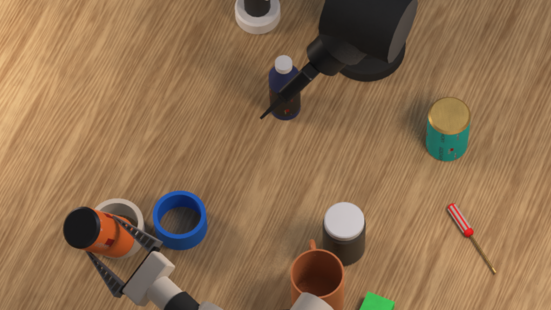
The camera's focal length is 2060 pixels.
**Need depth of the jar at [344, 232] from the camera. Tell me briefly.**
About 3.45 meters from the camera.

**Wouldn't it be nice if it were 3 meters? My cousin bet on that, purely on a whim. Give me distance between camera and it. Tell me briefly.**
3.45 meters.

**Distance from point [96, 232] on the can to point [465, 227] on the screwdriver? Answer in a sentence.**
They're about 0.71 meters apart.

